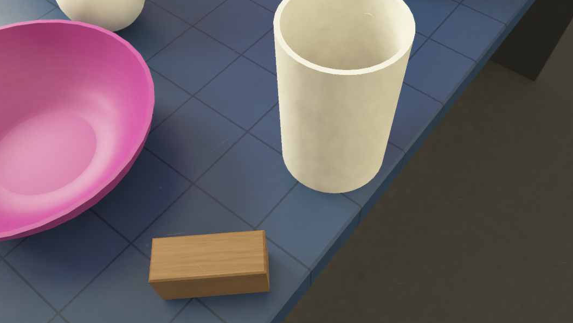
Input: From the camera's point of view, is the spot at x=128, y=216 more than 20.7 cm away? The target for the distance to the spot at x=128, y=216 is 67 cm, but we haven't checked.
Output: Yes.
